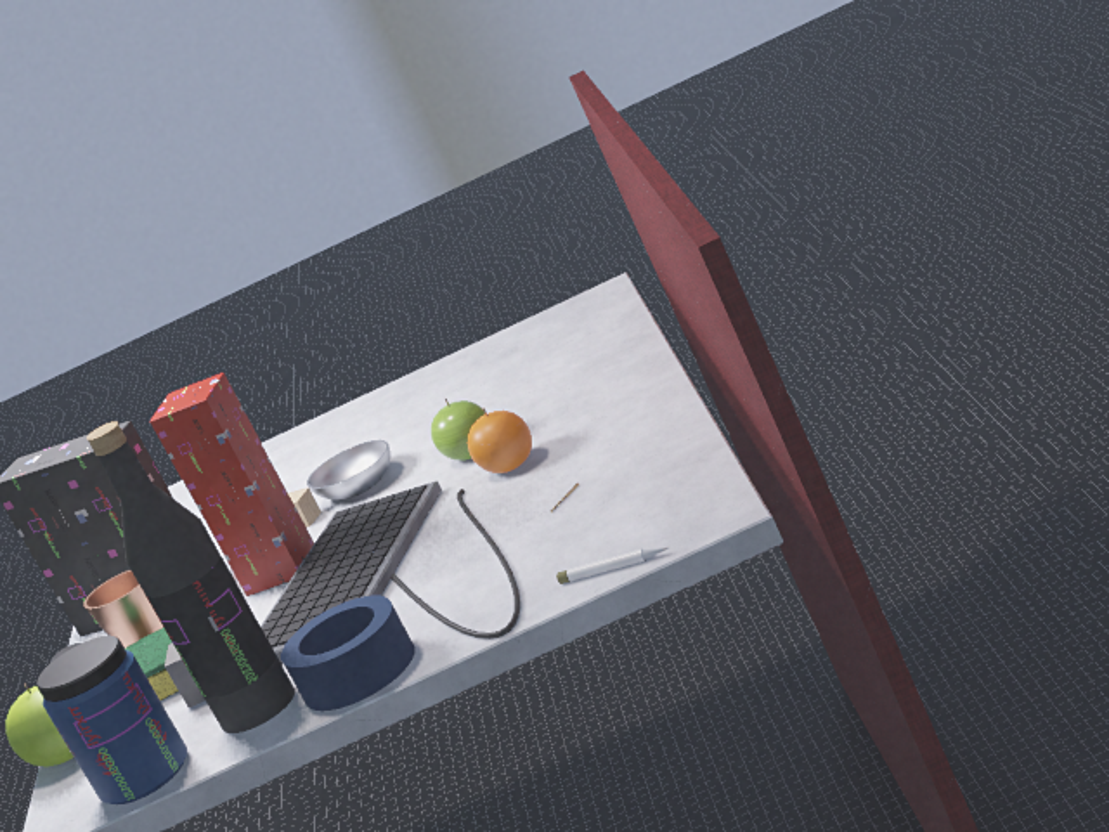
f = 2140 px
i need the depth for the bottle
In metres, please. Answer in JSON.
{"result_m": 1.89}
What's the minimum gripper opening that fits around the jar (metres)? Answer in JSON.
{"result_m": 0.09}
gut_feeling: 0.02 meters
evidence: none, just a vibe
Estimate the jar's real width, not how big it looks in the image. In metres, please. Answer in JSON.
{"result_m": 0.09}
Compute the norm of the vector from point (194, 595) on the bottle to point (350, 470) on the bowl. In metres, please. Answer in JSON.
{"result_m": 0.55}
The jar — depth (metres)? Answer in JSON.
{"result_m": 1.87}
